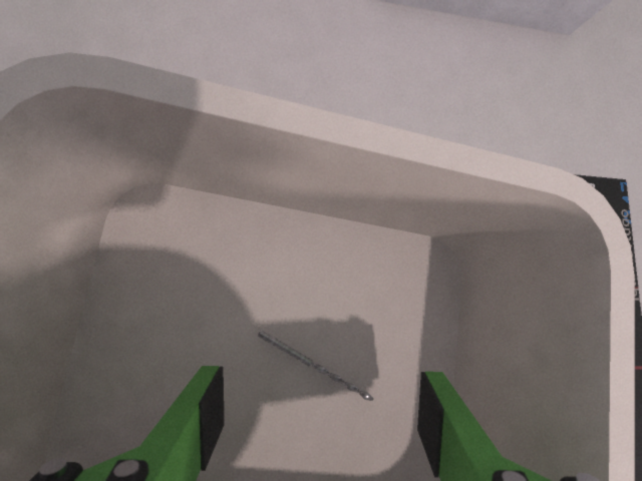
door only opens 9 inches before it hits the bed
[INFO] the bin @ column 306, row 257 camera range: 7 inches
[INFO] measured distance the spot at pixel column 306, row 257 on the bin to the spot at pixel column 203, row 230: 2 inches
